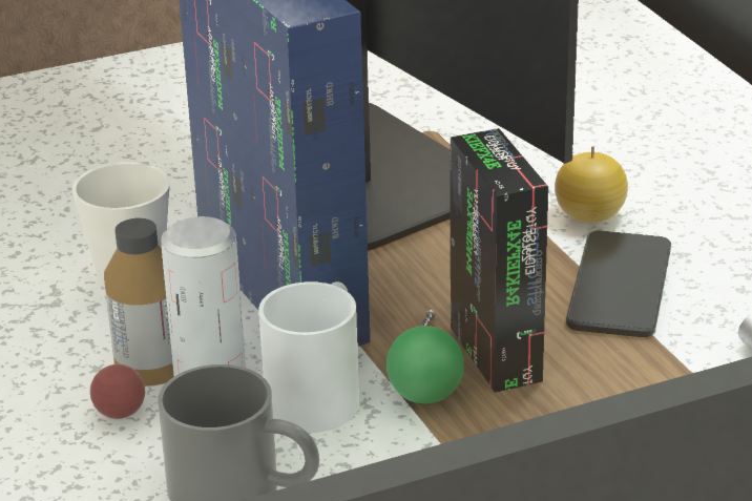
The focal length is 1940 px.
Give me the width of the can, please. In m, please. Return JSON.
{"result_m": 0.05}
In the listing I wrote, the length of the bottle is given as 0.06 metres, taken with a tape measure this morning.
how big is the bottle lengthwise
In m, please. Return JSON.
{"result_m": 0.06}
